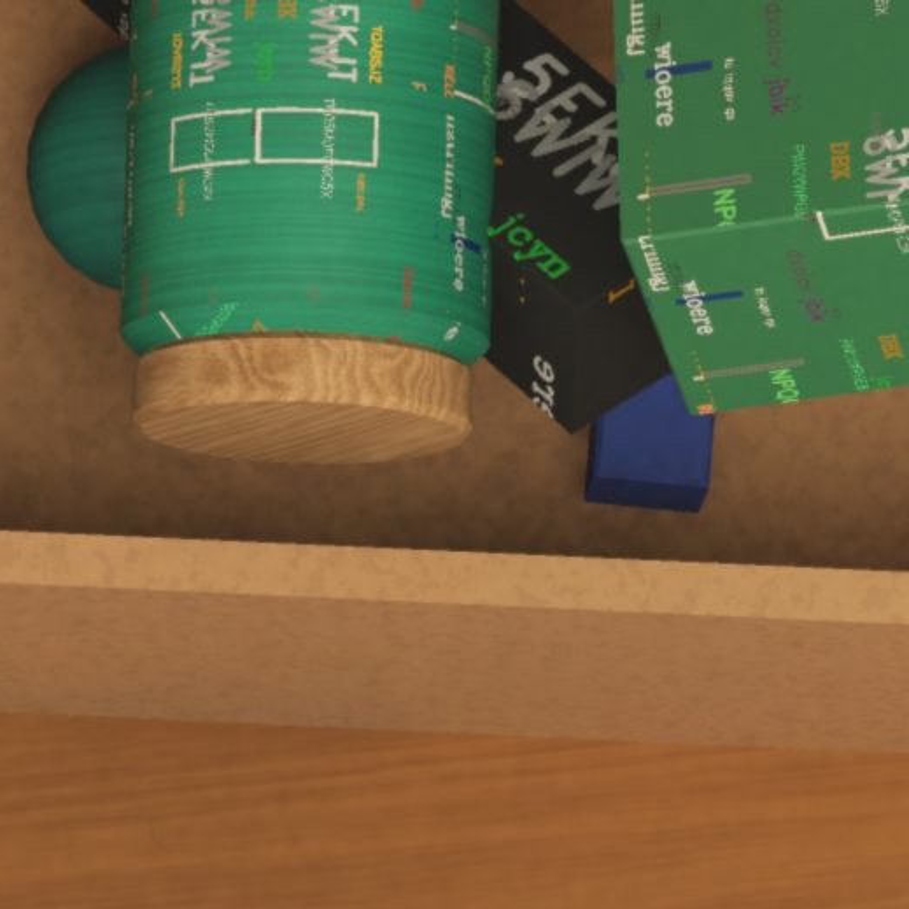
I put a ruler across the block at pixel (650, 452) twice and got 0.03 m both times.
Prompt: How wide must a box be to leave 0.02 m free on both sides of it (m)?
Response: 0.07

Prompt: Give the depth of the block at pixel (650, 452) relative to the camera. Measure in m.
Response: 2.32

